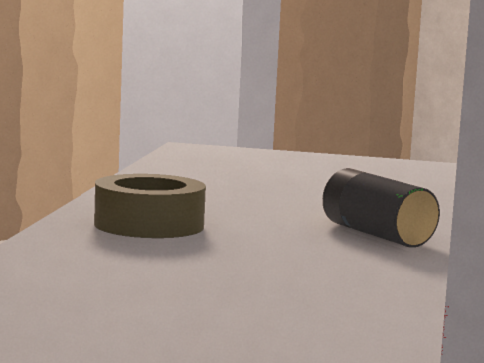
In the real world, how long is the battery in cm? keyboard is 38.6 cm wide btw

Approximately 5.5 cm

